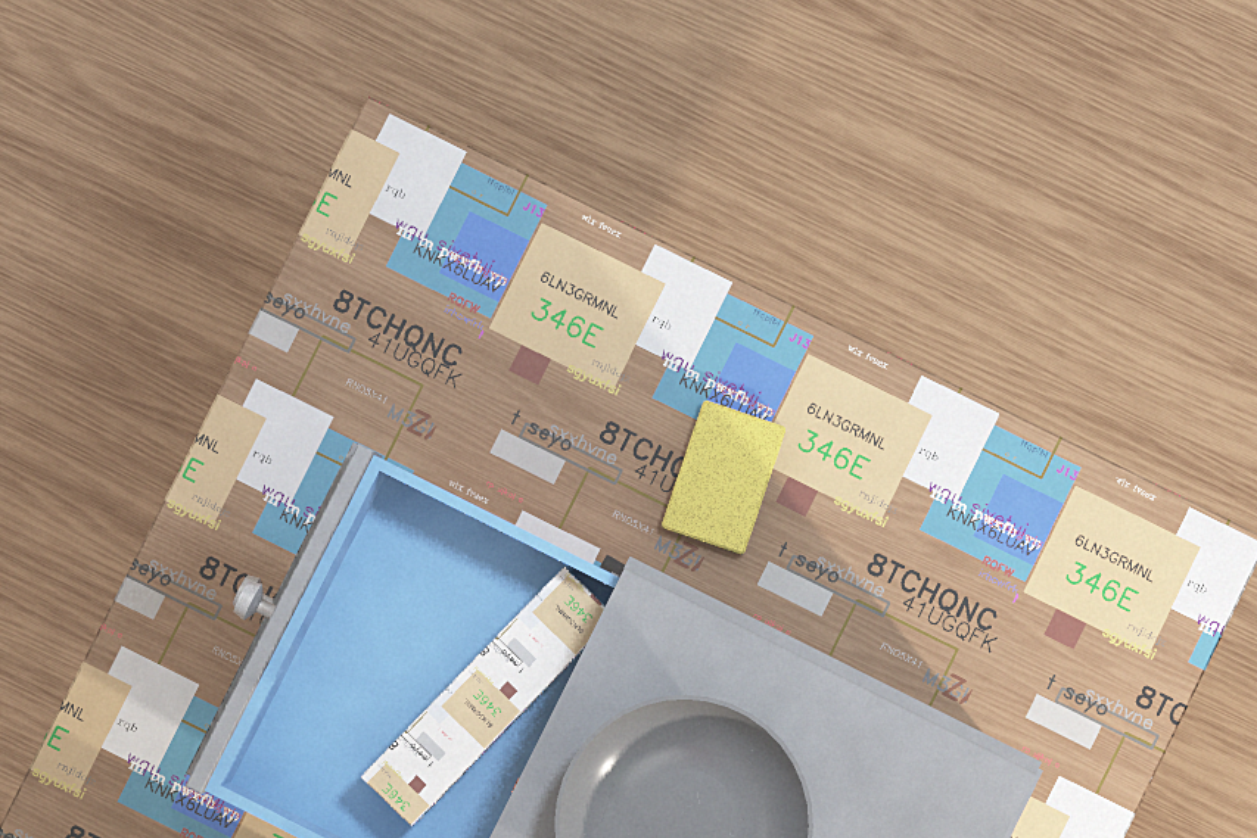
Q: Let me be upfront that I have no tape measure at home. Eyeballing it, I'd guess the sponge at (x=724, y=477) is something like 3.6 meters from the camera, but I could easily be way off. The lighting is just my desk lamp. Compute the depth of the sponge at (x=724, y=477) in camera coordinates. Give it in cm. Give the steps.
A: Real size ≈ 6.7 cm
Edges: (683, 463), (764, 491)
Size in pixels = √((764 - 683)² + (491 - 463)²) = 86 px
Focal length ≈ 4190 px
Distance from the camera = focal length · real size / size in pixels = 4190 · 6.7 / 86 = 326.4 cm
